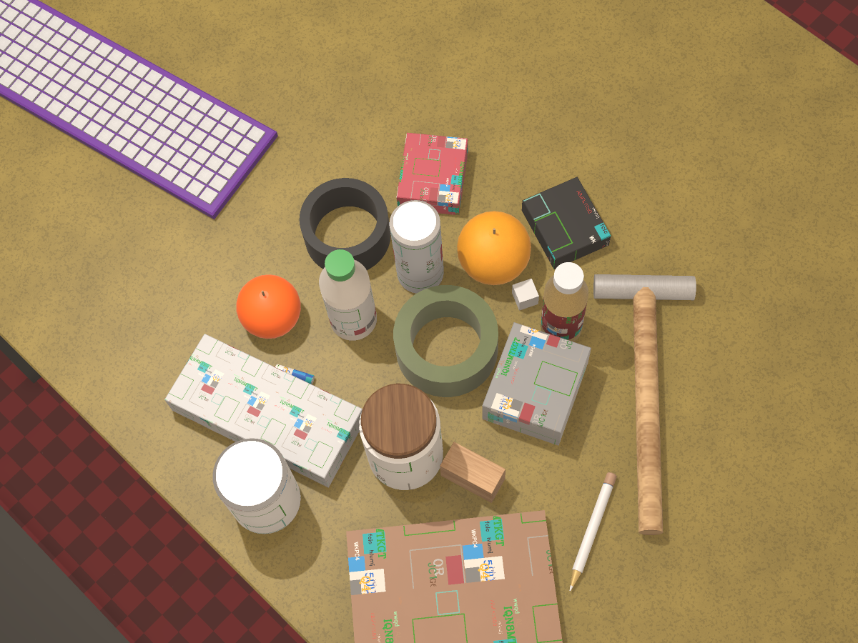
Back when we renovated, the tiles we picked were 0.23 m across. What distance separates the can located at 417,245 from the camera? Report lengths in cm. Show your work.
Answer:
Physical size ≈ 5.1 cm
Edge pixels: (393, 249), (441, 242)
Size in pixels = √((441 - 393)² + (249 - 242)²) = 49 px
Focal length ≈ 1290 px
Depth = focal length · physical size / size in pixels = 1290 · 5.1 / 49 = 134.3 cm
